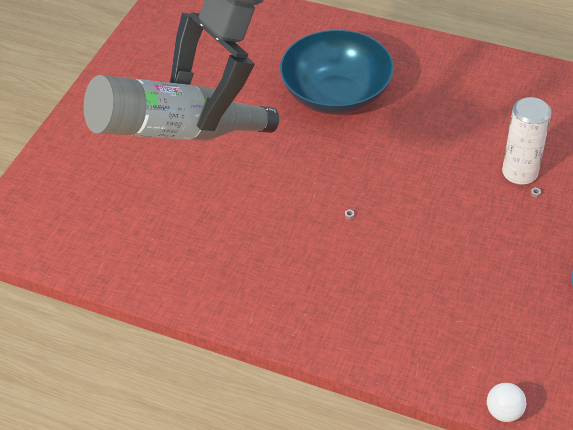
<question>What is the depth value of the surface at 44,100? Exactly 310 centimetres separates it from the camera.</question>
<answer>It's 310 centimetres away.</answer>
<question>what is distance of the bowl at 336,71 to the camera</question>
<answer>175.5 centimetres from the camera.</answer>
